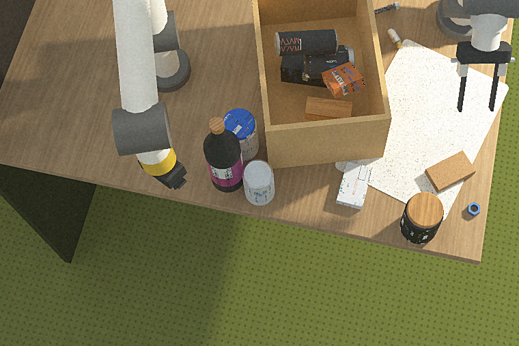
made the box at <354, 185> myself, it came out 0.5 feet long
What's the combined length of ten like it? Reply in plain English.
That would be 5 feet.

